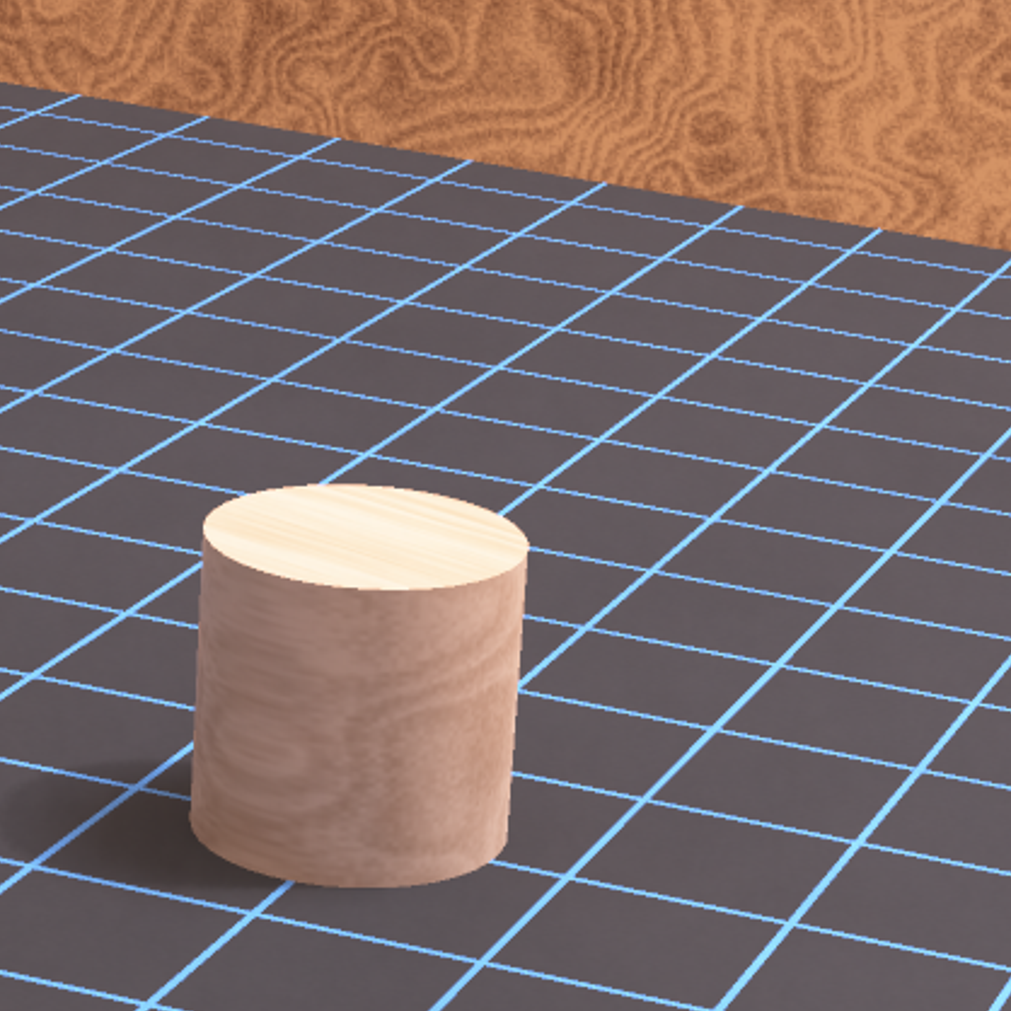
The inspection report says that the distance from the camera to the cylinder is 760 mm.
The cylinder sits 760 mm from the camera.
